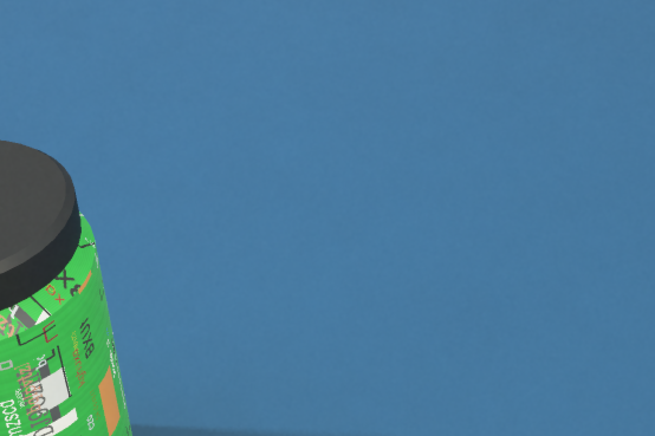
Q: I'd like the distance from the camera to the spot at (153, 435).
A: 0.376 metres.
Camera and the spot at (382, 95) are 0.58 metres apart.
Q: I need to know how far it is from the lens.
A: 0.58 metres.
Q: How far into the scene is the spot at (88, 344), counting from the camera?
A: 0.315 metres.
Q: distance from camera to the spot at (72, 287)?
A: 0.301 metres.
